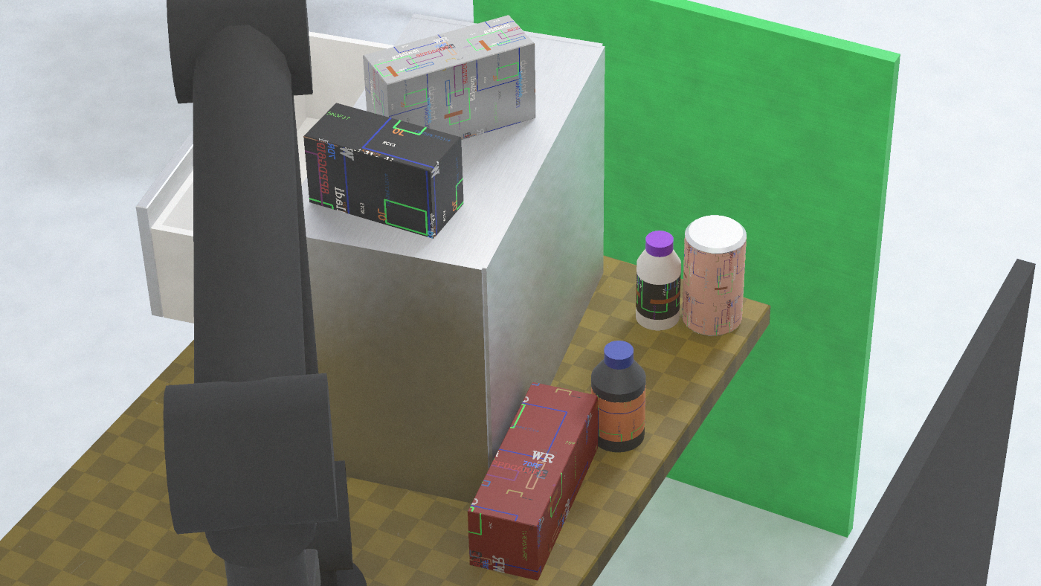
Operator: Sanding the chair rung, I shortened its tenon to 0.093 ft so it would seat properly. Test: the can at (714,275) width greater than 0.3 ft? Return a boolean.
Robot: False
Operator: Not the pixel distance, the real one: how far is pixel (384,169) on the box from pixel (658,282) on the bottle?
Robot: 1.5 ft.
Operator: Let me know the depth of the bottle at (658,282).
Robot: 8.3 ft.
